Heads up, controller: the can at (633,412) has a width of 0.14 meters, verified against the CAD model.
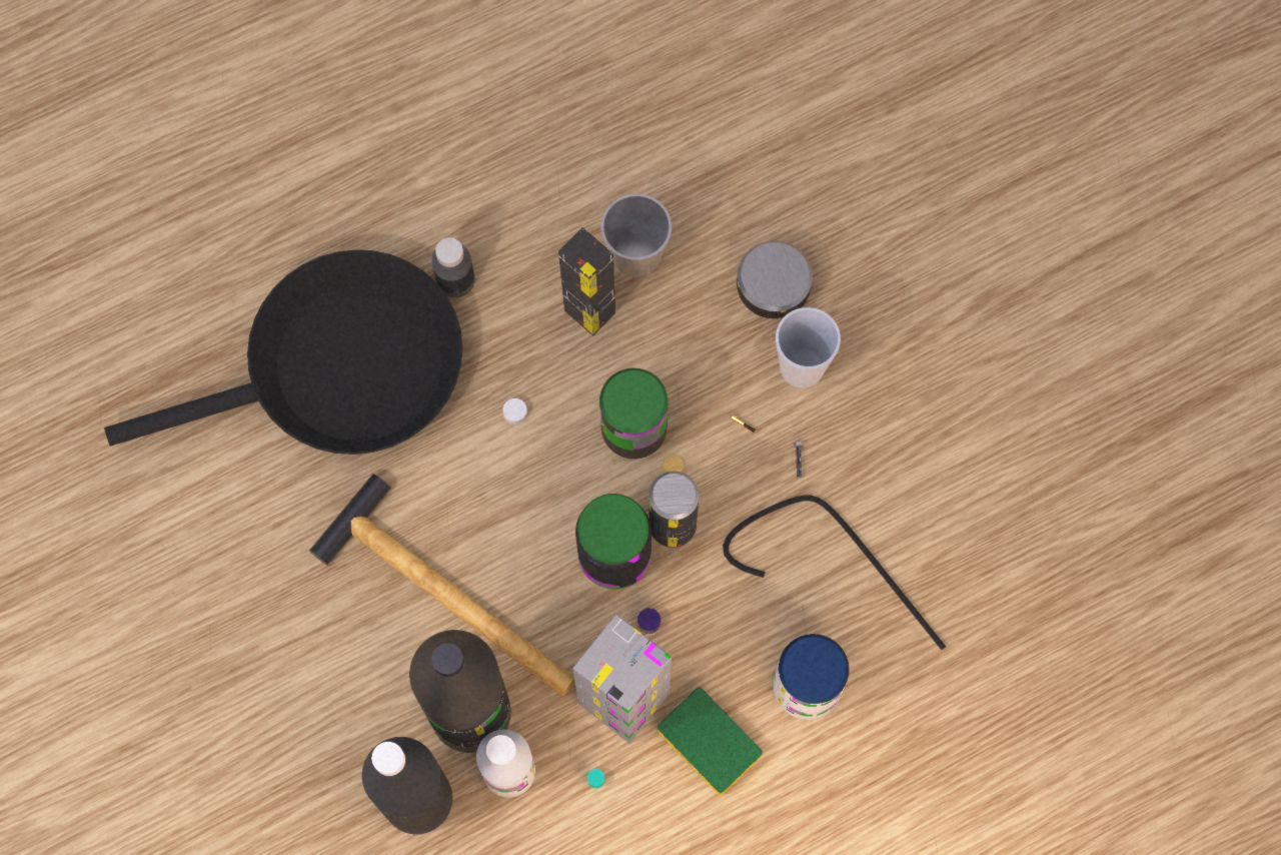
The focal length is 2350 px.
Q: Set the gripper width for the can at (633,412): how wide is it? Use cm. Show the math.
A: Physical span ≈ 14.0 cm, as given
So the width is 14.0 cm.
